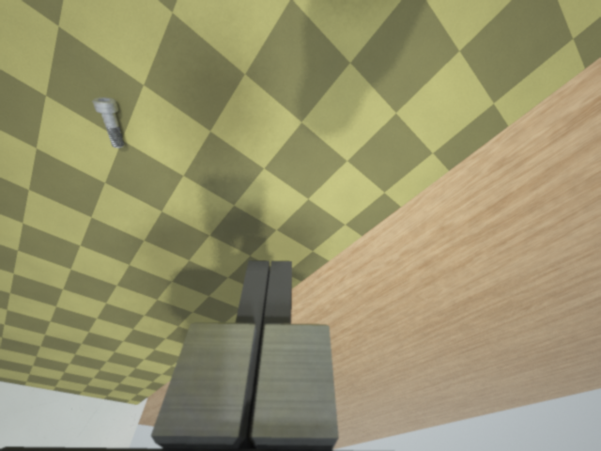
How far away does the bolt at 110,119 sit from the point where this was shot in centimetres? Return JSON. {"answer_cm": 12.5}
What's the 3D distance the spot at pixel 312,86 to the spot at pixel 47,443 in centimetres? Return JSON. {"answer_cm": 55.9}
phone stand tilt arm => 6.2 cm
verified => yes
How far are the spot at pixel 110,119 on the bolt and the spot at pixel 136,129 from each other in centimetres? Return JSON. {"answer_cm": 1.2}
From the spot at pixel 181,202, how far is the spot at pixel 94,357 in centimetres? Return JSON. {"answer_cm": 28.9}
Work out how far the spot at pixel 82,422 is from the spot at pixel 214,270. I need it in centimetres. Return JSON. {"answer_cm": 40.5}
